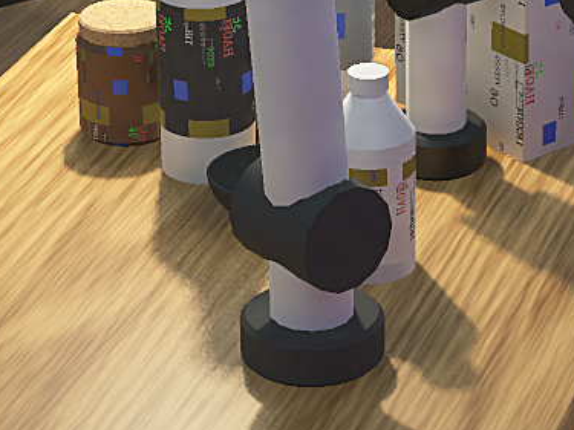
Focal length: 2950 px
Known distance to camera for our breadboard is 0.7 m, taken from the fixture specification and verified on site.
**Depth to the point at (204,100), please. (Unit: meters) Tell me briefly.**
Approximately 2.3 m.

